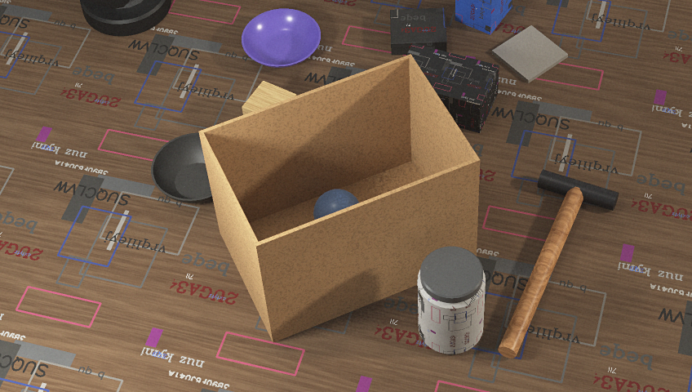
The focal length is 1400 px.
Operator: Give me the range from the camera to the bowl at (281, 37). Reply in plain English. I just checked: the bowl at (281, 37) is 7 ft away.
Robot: The bowl at (281, 37) sits 7 ft from the camera.
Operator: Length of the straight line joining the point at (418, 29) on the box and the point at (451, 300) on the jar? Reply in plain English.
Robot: A straight line from the point at (418, 29) on the box to the point at (451, 300) on the jar would be 2 ft long.
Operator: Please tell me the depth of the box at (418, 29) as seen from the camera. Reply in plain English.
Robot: In camera coordinates, the box at (418, 29) has a depth of 7 ft.
